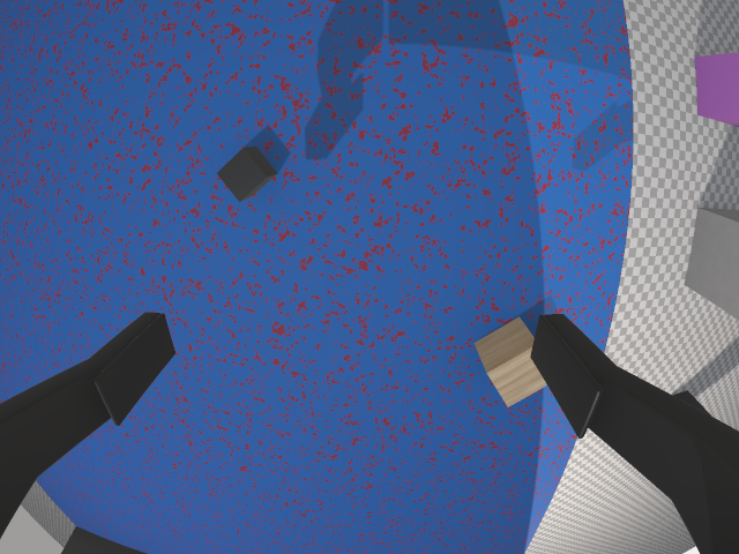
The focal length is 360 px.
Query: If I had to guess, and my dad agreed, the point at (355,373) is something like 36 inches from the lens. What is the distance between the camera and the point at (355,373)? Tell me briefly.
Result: Estimated at 8.2 inches.
